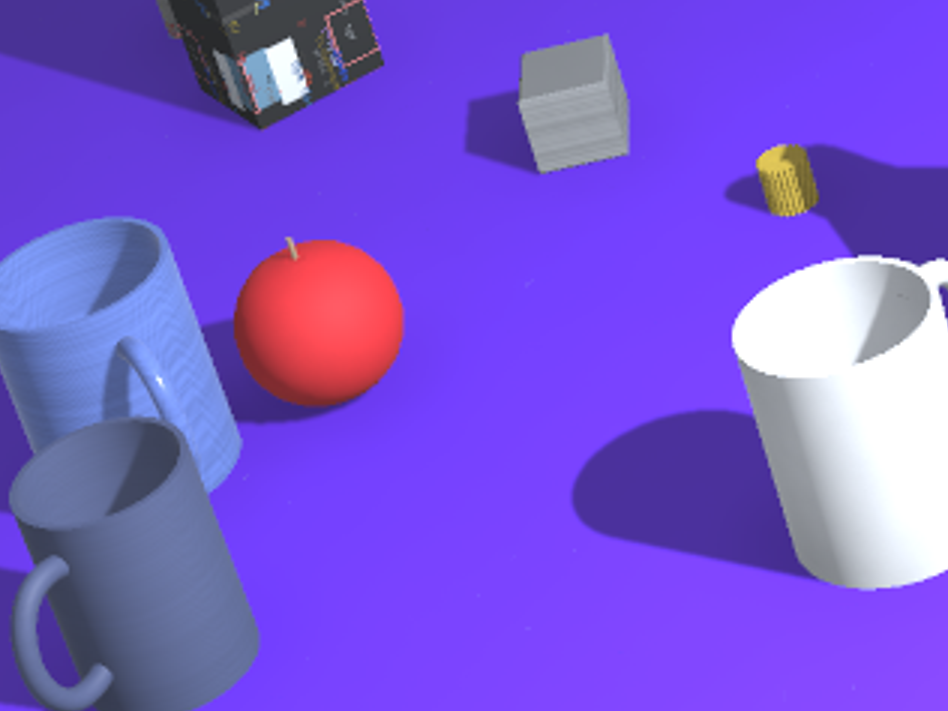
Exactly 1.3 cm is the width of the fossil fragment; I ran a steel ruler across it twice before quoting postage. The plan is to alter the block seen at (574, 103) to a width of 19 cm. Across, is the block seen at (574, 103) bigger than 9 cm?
No
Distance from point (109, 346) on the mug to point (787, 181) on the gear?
31 cm
